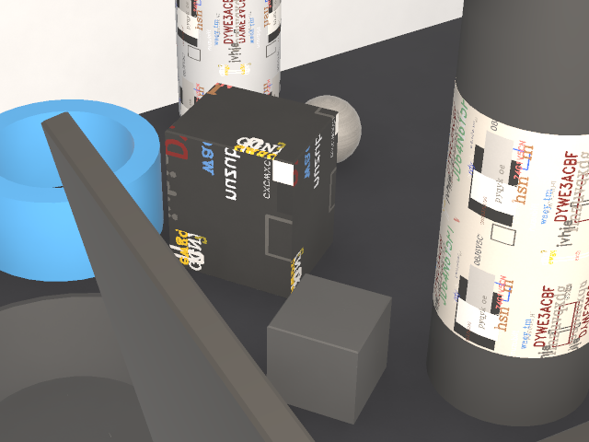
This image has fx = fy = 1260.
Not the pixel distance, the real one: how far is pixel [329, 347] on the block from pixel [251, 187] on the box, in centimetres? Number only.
10.1
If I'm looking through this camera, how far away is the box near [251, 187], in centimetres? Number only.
60.3
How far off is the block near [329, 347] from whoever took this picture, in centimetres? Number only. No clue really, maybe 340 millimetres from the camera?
53.9
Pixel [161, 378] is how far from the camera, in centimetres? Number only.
34.1
